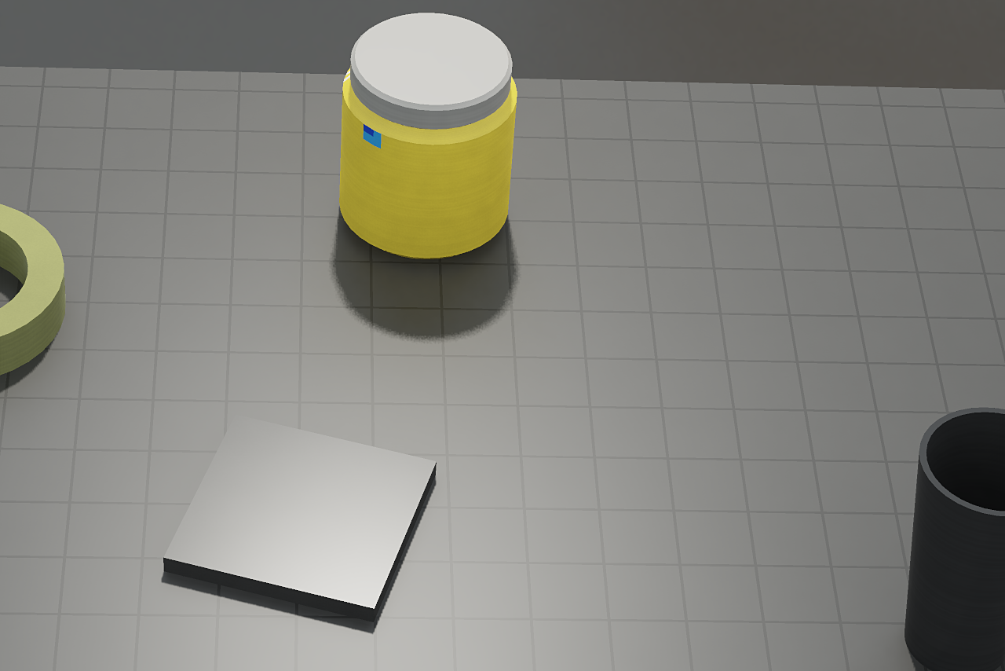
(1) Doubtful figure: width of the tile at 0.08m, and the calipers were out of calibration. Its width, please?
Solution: 0.1m
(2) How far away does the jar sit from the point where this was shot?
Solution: 1.48m
